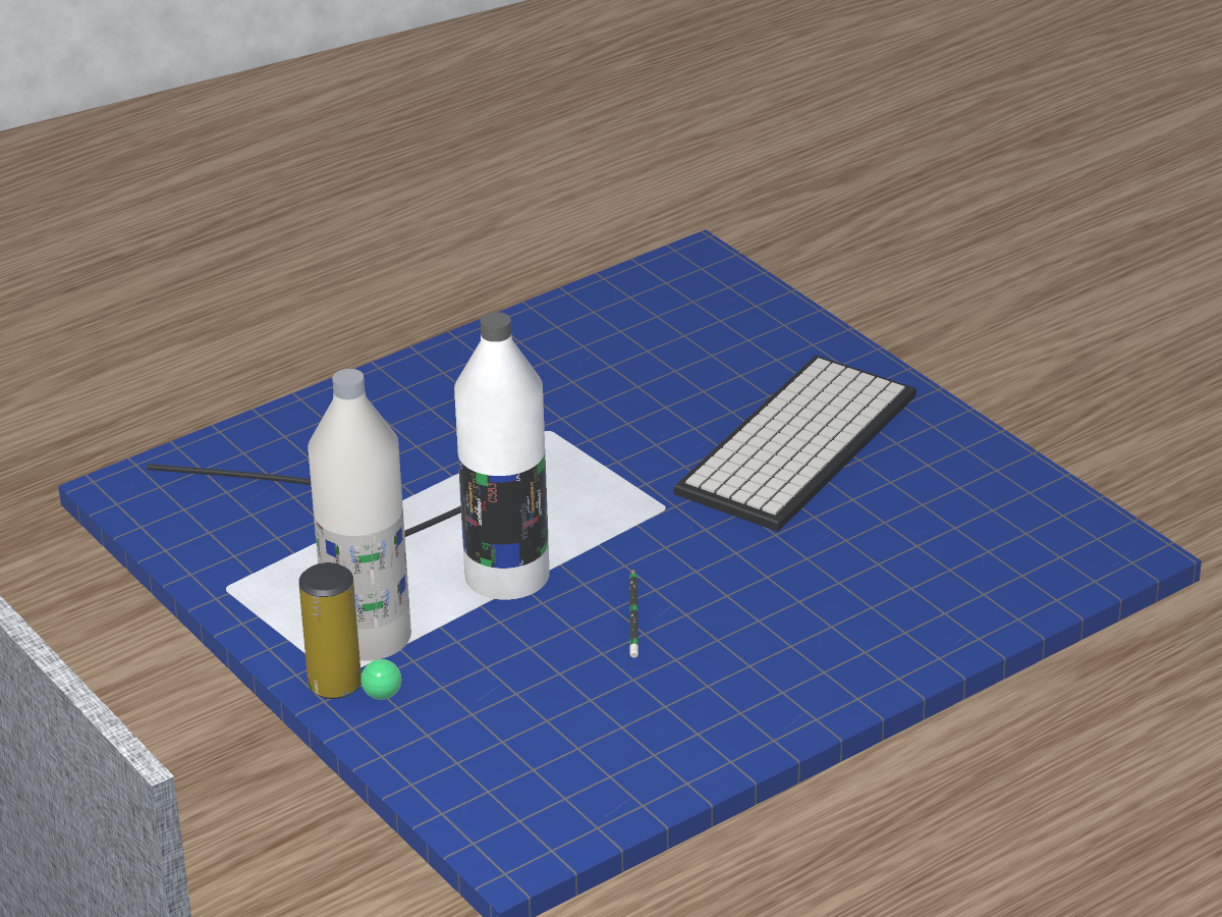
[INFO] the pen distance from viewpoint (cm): 329
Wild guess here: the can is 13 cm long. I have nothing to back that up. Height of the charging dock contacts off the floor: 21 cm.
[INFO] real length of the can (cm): 14
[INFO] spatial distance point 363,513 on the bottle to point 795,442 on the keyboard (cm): 58
